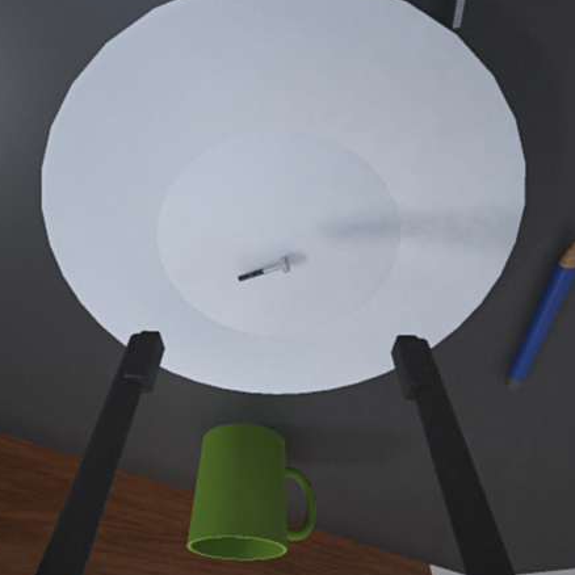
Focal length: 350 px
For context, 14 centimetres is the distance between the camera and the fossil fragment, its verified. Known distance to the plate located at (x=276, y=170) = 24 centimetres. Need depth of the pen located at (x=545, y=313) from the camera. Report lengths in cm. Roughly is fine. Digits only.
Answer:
33
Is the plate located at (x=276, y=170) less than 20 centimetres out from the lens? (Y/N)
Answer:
N
